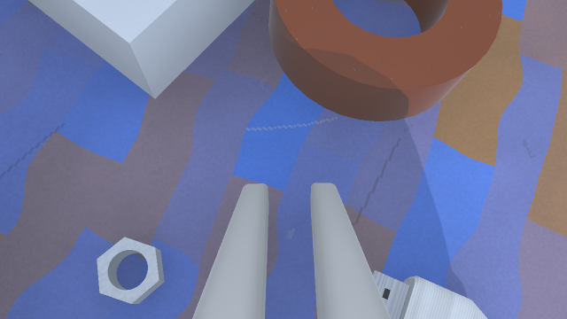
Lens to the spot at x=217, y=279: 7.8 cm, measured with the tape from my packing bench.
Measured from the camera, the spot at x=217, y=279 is 7.8 cm away.
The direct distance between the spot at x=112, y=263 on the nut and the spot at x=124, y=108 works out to 4.1 cm.
